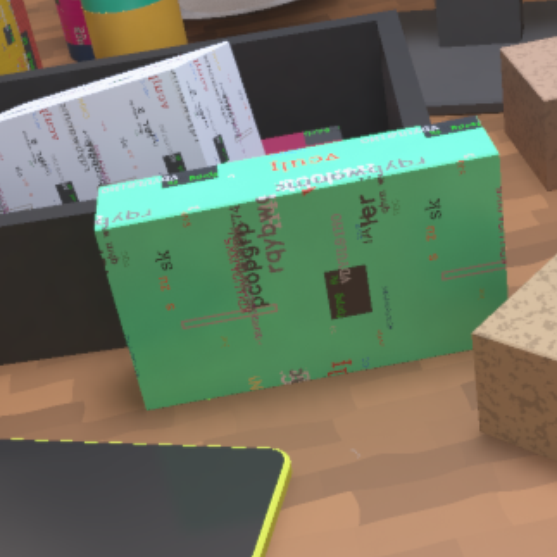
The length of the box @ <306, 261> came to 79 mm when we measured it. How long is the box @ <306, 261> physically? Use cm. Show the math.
Physical size ≈ 7.9 cm (your figure)
No estimate is needed, so the answer is 7.9 cm.
